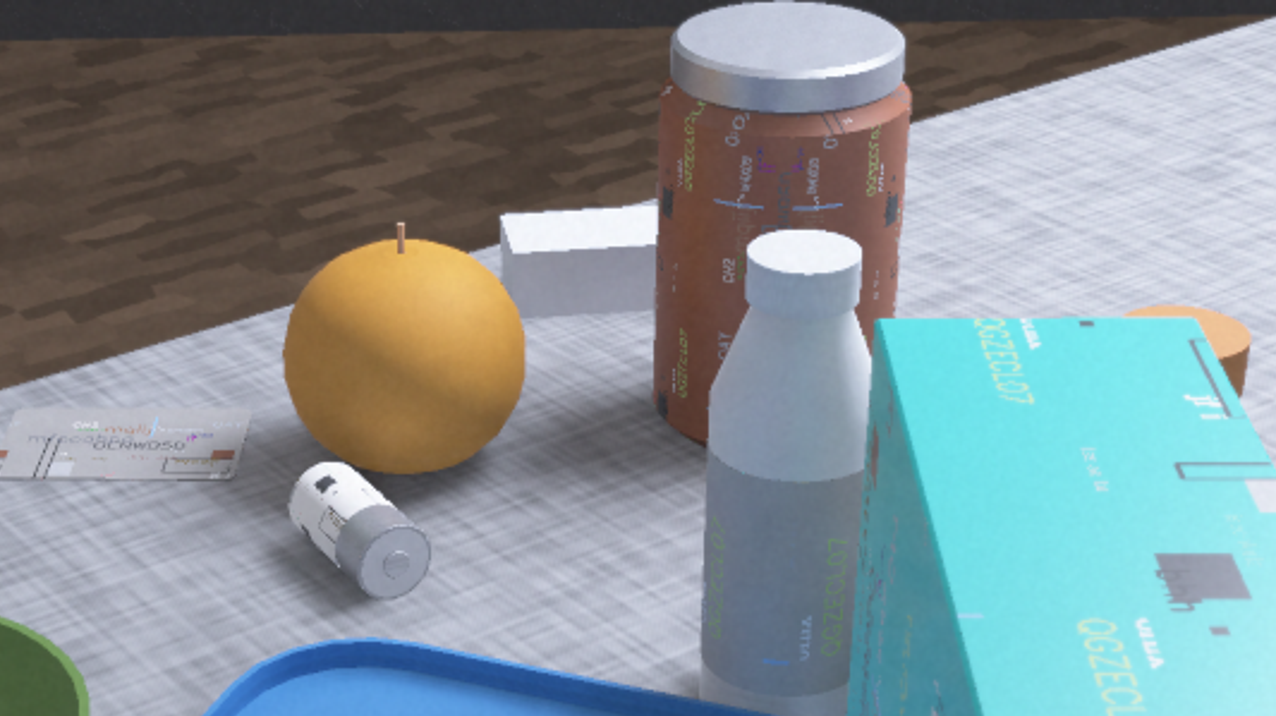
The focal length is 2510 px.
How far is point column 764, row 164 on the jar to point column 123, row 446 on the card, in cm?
24.4 cm
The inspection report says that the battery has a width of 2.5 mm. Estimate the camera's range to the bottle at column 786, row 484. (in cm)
67 cm
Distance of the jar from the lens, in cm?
80.1 cm
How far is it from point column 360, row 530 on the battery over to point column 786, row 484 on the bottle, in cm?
15.7 cm
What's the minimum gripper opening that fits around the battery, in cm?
2.5 mm can't be right. It looks like about 2.5 cm.
